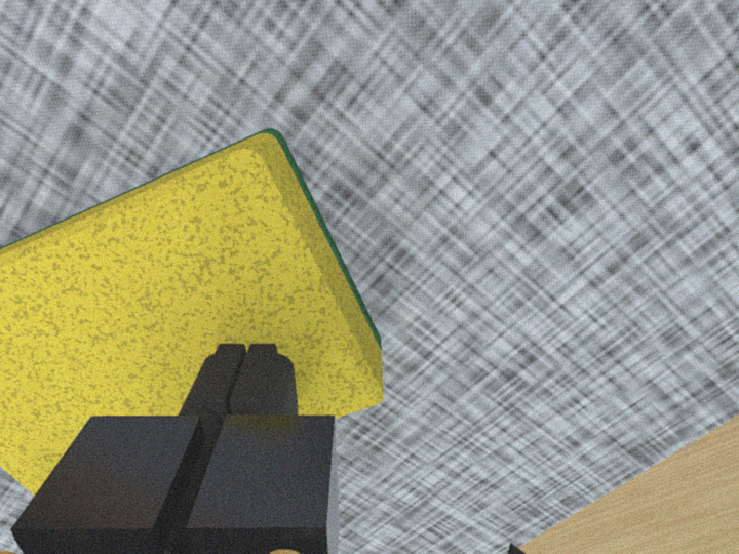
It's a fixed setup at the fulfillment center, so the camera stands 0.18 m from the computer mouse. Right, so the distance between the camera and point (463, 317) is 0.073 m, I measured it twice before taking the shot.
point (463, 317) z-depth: 0.073 m
